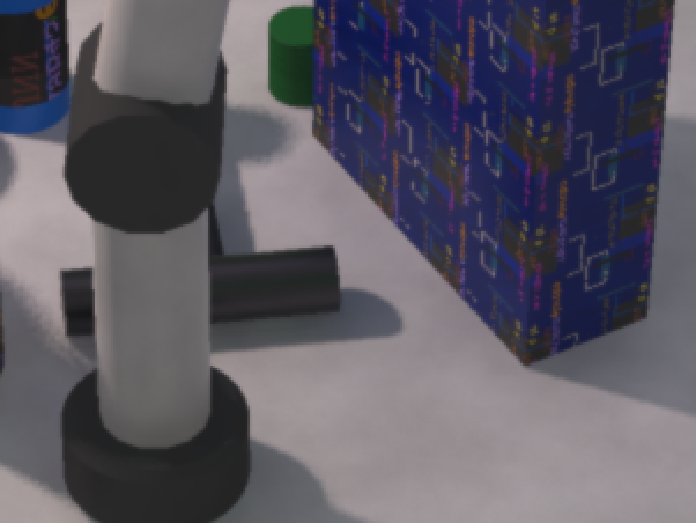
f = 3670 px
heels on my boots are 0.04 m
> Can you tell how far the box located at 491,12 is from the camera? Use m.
It's 1.38 m away.
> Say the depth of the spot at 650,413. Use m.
1.44 m or so.
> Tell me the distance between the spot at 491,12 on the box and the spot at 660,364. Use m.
~0.17 m
